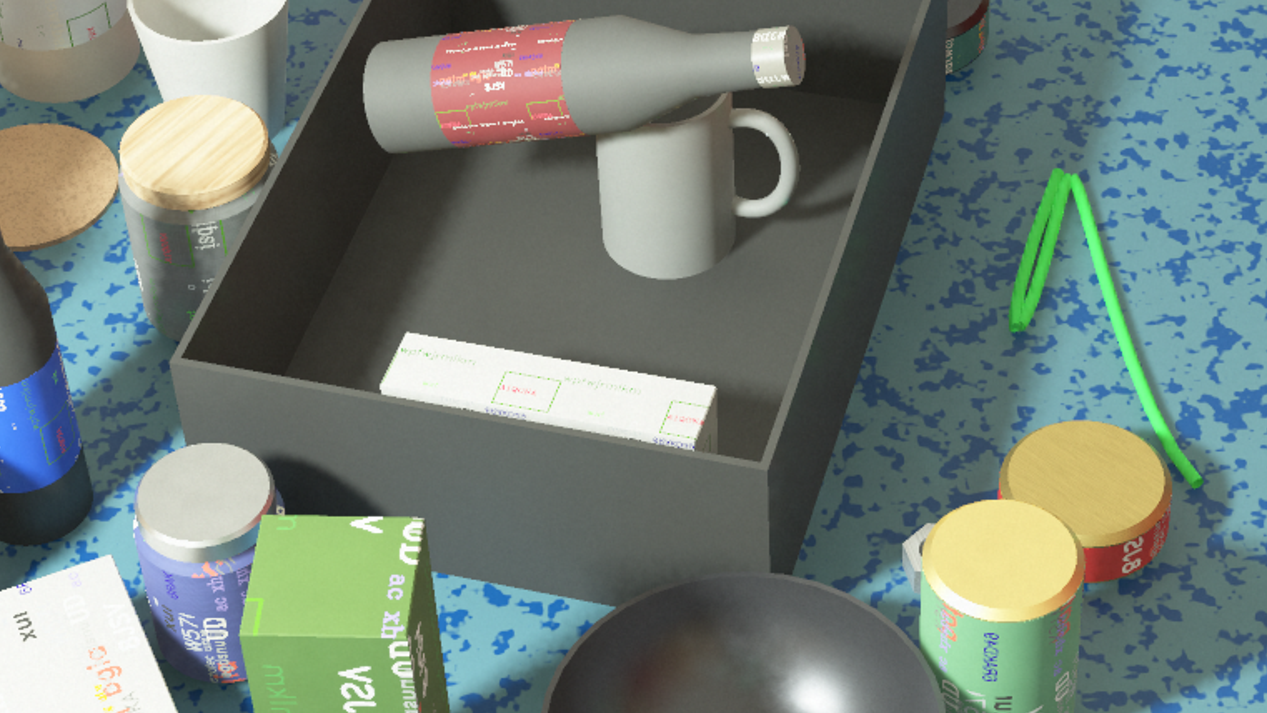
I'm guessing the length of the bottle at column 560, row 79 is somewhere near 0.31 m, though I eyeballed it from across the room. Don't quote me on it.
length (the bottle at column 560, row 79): 0.24 m
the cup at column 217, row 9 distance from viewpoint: 1.91 m
